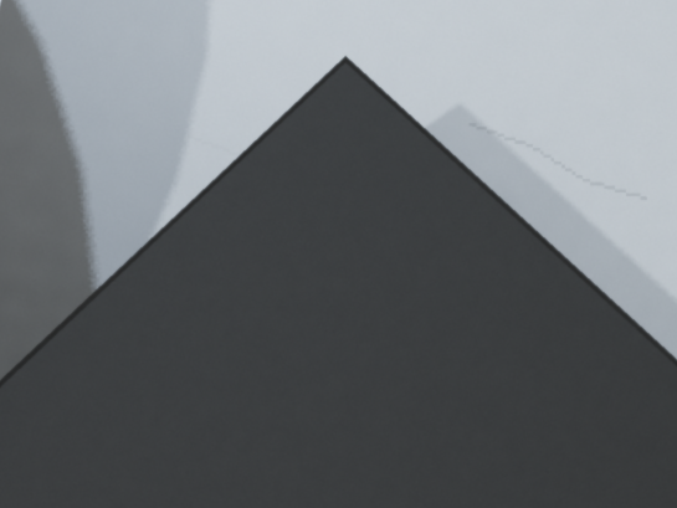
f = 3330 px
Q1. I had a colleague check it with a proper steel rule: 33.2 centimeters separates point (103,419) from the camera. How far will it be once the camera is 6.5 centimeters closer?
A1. It works out to 26.7 centimeters.

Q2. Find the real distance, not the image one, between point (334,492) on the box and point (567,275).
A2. It comes to 3.3 centimeters.

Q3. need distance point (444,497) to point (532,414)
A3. It comes to 1.2 centimeters.

